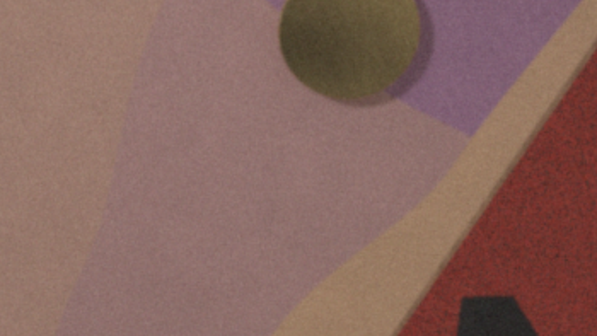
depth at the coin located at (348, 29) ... 15.1 cm.
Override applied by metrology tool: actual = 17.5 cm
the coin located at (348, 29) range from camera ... 17.5 cm.
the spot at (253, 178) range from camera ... 19 cm.
